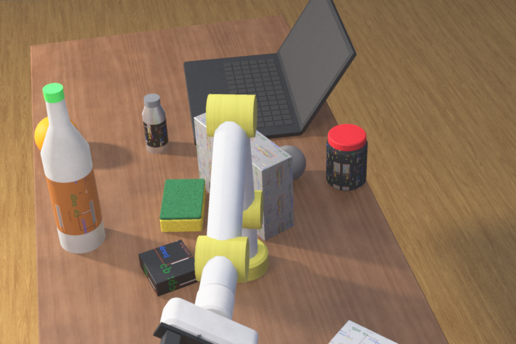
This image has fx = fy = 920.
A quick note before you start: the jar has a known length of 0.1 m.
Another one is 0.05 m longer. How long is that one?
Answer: 0.15 m
